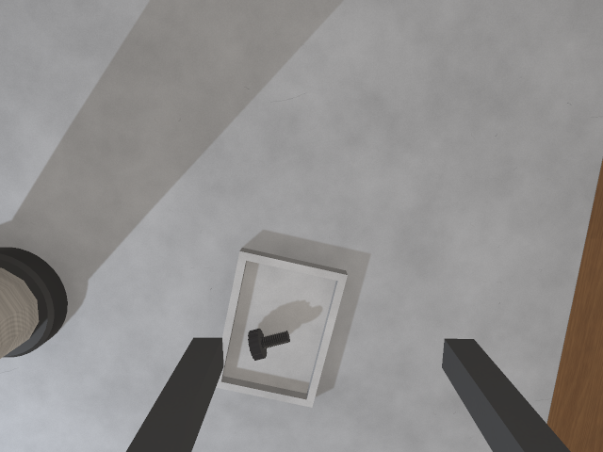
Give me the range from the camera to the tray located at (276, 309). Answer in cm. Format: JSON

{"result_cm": 30.5}

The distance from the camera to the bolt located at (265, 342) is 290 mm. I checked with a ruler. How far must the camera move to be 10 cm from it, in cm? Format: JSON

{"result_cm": 19}

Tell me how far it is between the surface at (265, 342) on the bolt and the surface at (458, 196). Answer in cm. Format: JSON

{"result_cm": 19}

